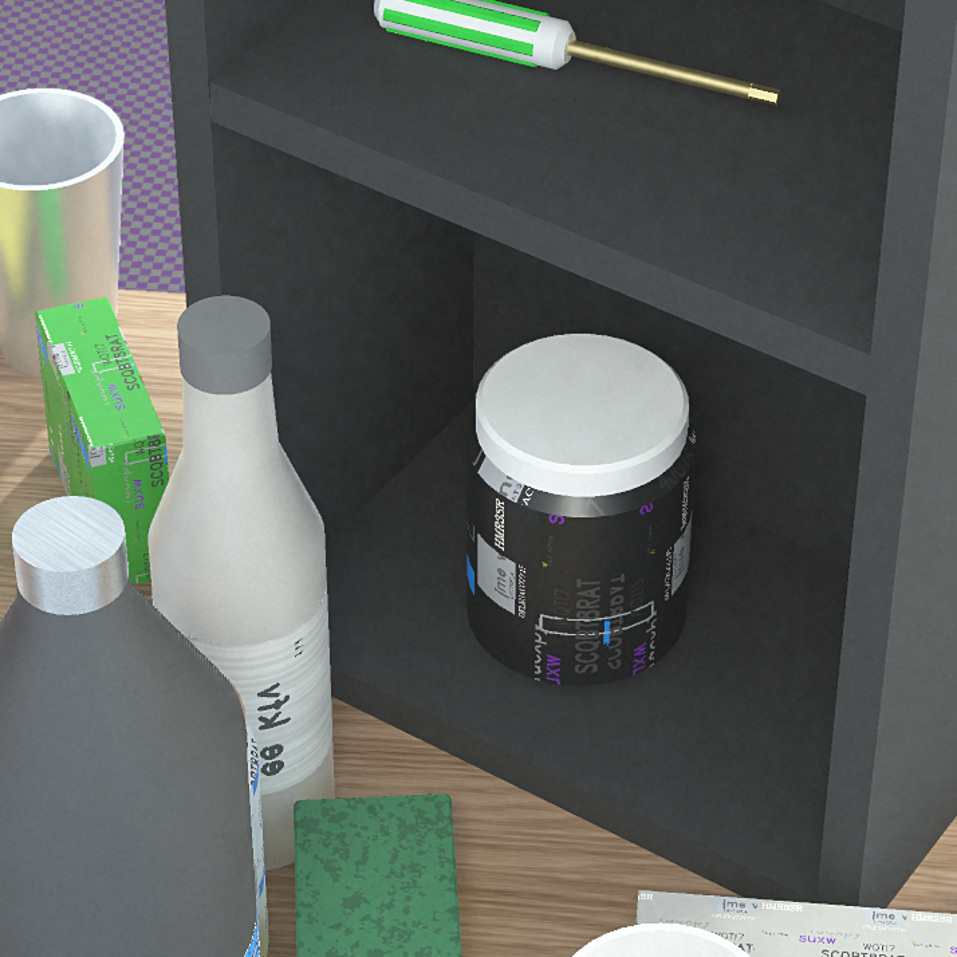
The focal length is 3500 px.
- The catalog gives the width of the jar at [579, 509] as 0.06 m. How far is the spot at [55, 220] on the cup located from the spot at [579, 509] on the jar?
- about 0.21 m
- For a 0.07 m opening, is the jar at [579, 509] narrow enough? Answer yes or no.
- yes
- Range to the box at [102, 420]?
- about 0.97 m
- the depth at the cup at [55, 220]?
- about 1.02 m
